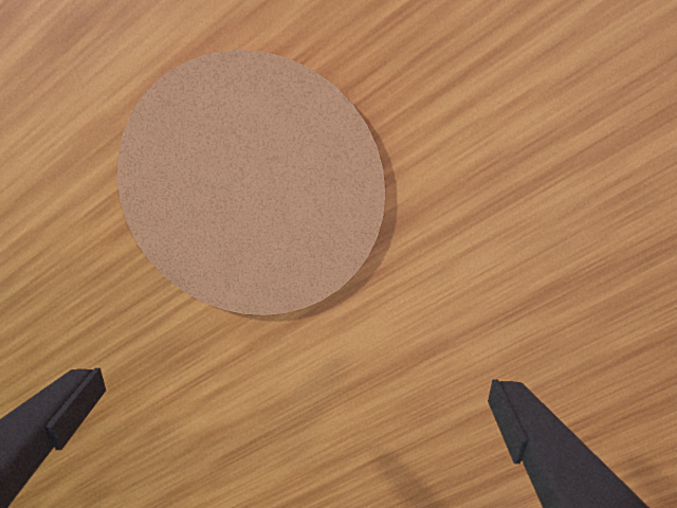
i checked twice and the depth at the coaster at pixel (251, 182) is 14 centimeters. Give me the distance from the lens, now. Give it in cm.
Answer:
14
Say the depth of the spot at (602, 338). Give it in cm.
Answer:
16.3
